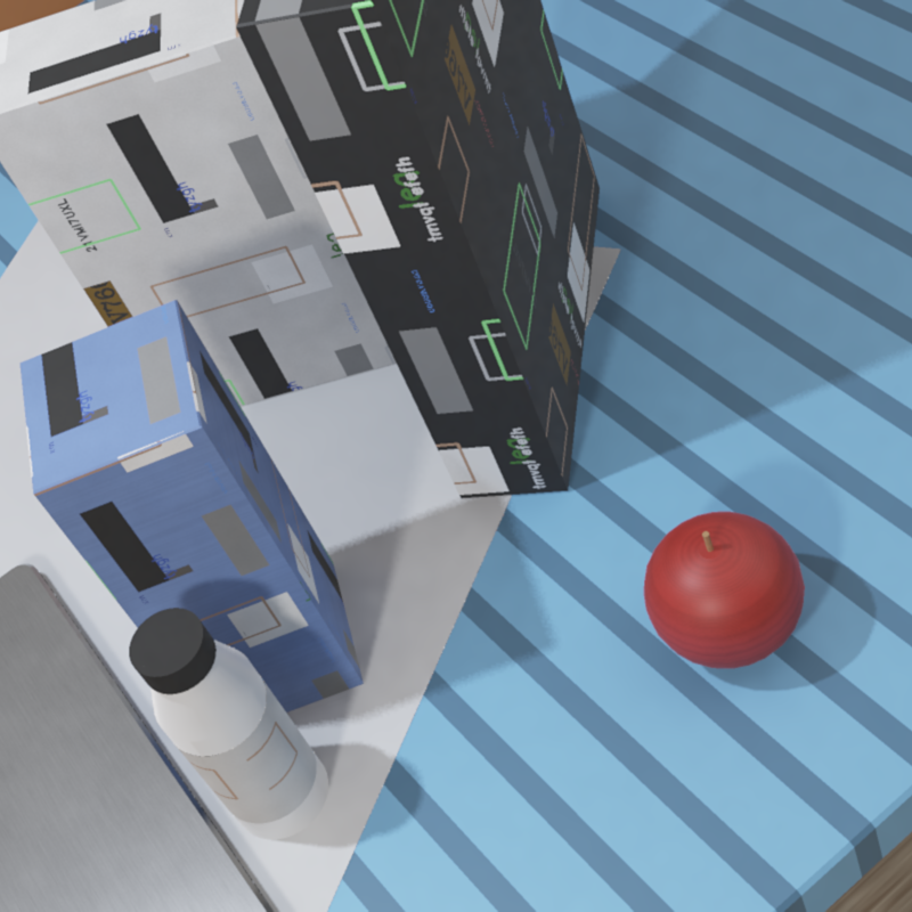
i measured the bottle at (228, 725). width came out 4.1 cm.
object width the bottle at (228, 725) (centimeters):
4.1
